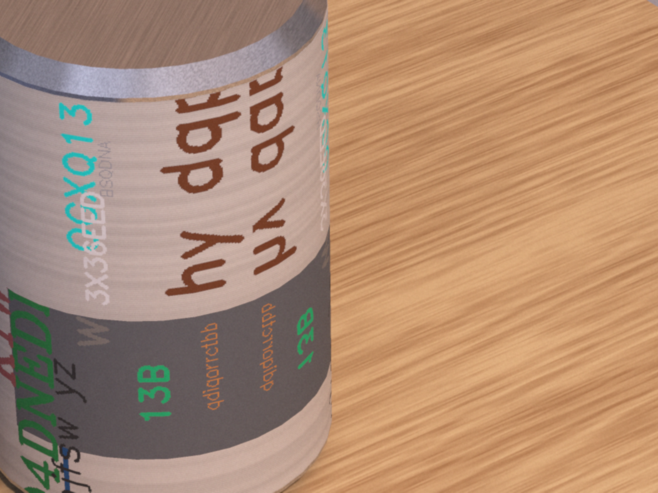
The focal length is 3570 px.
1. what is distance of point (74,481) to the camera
It's 72.6 cm away.
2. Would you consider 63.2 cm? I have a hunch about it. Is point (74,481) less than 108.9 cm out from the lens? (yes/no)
yes
